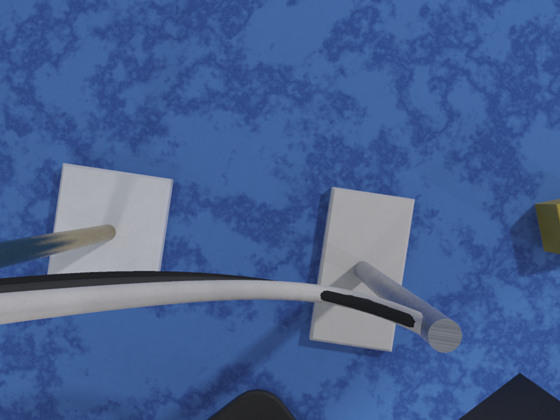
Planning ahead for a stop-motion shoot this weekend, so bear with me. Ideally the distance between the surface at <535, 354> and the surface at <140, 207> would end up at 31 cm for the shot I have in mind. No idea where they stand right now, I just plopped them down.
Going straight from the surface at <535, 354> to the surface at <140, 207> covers 35 cm.
